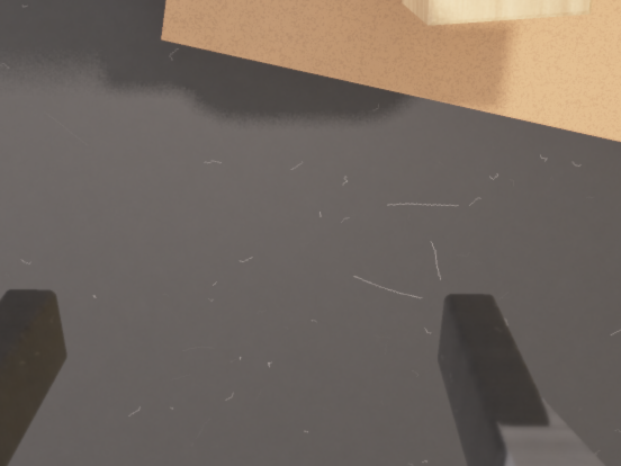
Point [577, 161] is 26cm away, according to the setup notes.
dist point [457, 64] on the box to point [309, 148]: 7cm.
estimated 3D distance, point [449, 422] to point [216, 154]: 18cm.
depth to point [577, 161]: 26cm.
